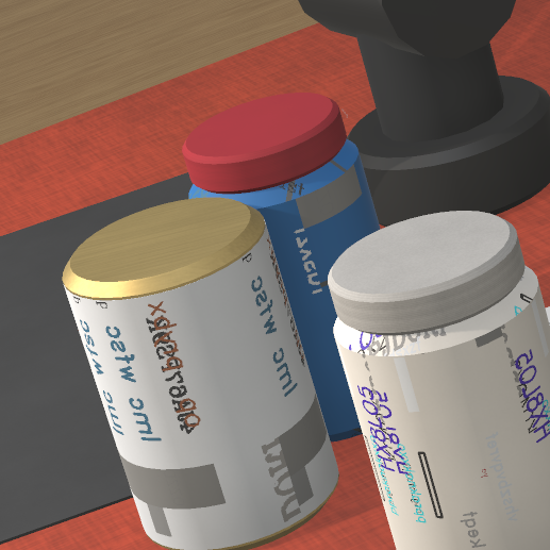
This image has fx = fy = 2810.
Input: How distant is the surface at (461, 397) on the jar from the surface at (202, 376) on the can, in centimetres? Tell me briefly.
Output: Around 10.9 centimeters, point to point.
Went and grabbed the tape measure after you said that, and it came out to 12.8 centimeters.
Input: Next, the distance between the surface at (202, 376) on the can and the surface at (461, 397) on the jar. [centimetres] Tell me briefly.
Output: Straight line: 12.8 centimeters.
